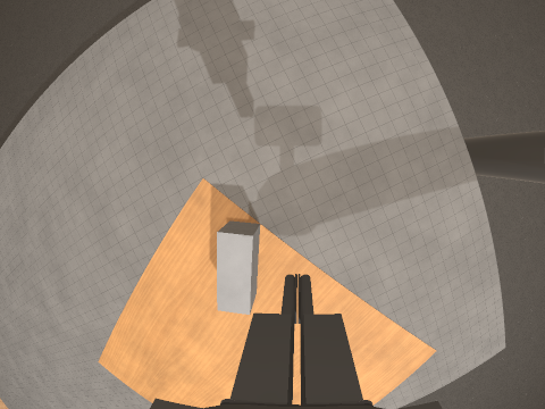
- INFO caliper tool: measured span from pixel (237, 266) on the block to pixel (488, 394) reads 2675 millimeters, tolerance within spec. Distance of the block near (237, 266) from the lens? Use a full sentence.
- Along the camera's viewing axis, the block near (237, 266) is 290 millimeters out.
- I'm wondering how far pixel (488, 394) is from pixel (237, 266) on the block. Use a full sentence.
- The Euclidean distance from pixel (237, 266) on the block to pixel (488, 394) measures 2675 millimeters.
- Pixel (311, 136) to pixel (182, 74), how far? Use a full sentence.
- The straight-line distance between pixel (311, 136) and pixel (182, 74) is 189 millimeters.
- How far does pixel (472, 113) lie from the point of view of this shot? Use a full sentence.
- Along the camera's viewing axis, pixel (472, 113) is 1149 millimeters out.
